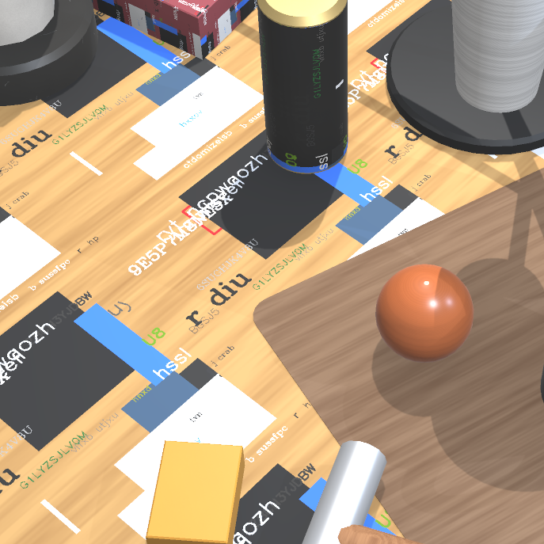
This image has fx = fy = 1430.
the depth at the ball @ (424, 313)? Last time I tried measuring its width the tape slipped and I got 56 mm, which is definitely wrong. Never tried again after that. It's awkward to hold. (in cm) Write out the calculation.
Actual size ≈ 5.5 cm
Edge pixels: (387, 344), (462, 281)
Size in the image = sqrt((462 - 387)^2 + (344 - 281)^2) = 98 px
Depth = focal length * actual size / size in the image = 1430 * 5.5 / 98 = 80.3 cm
